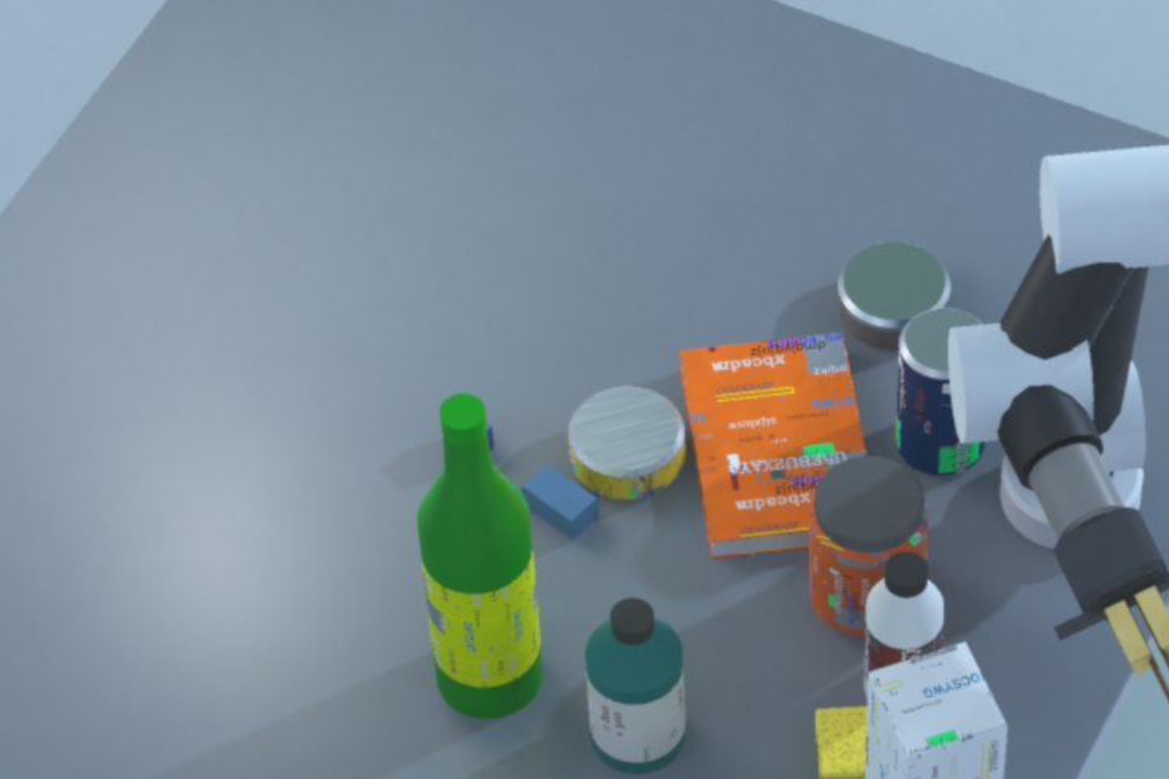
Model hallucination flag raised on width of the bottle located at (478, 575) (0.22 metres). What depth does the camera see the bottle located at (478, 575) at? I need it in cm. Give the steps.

True size ~ 7.3 cm
Endpoints: (423, 562), (531, 549)
Size in the image = sqrt((531 - 423)**2 + (562 - 549)**2) = 109 px
Focal length ~ 4110 px
Distance from the camera = focal length * true size / size in the image = 4110 * 7.3 / 109 = 275.3 cm
